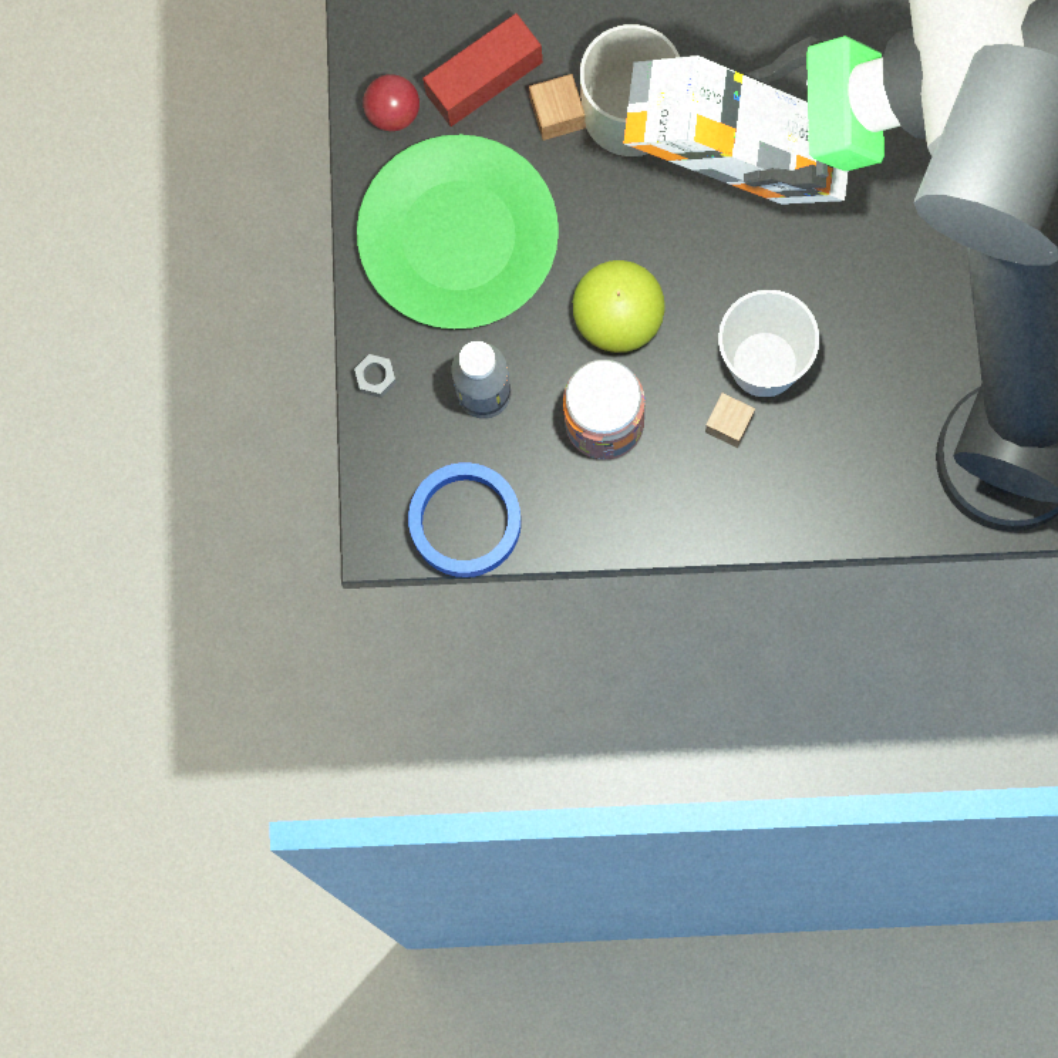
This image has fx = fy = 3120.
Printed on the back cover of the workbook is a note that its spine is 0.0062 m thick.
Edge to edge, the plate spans 0.18 m.
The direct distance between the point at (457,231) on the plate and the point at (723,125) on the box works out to 0.43 m.
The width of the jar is 0.07 m.
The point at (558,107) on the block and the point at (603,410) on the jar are 0.3 m apart.
